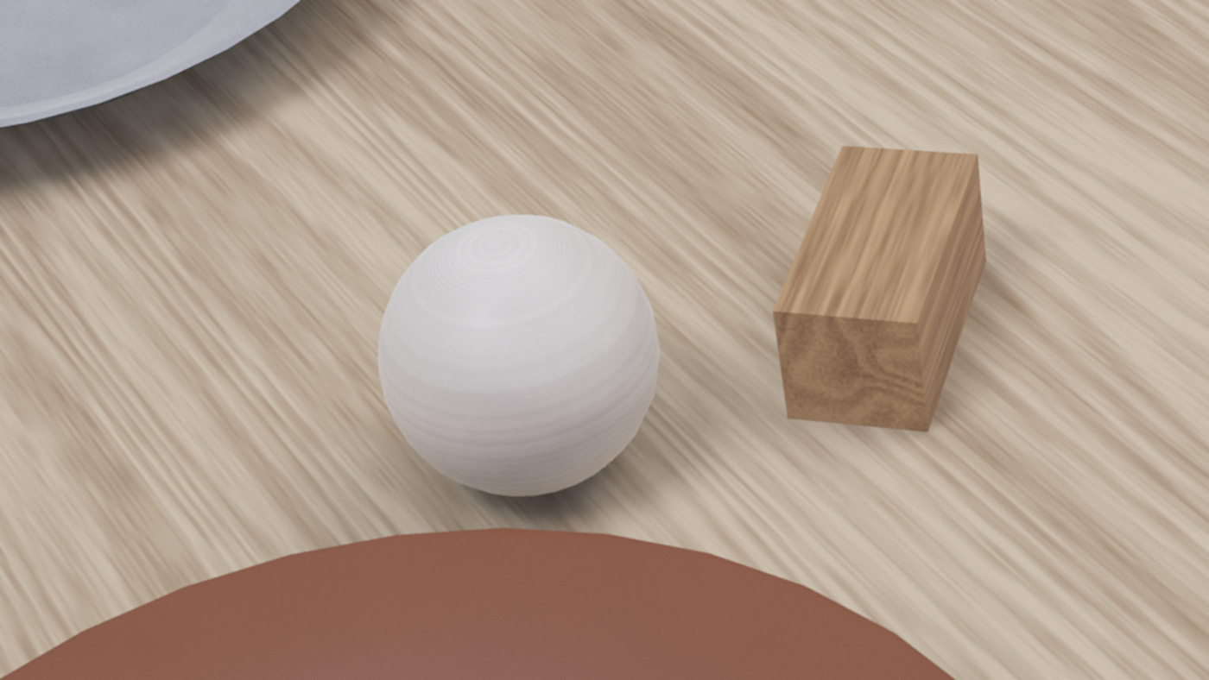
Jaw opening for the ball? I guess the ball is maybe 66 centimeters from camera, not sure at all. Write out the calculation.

Distance ≈ 54.9 cm
Edges: (419, 255), (617, 454)
Apparent size = √((617 − 419)² + (454 − 255)²) = 281 px
Focal length ≈ 2820 px
Physical size = distance × apparent size / focal length = 54.9 × 281 / 2820 = 5.5 cm
